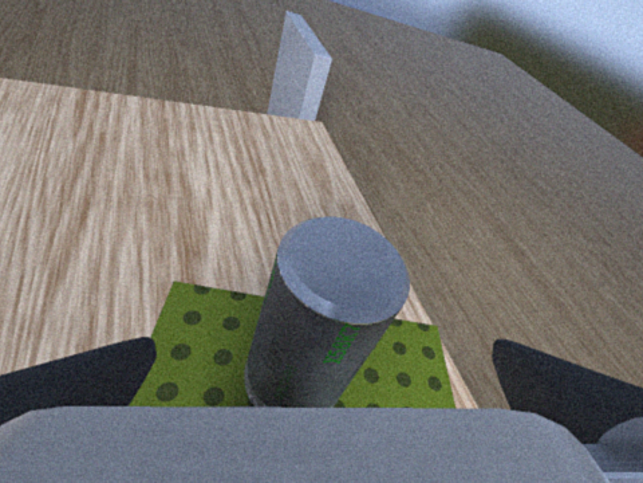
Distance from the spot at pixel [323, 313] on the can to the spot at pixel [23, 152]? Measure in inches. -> 12.9
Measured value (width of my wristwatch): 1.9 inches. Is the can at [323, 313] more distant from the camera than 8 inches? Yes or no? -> No
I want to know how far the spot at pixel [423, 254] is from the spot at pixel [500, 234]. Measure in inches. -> 21.2
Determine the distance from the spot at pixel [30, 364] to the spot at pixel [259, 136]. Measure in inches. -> 12.6
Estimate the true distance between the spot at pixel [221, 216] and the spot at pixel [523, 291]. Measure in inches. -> 58.2
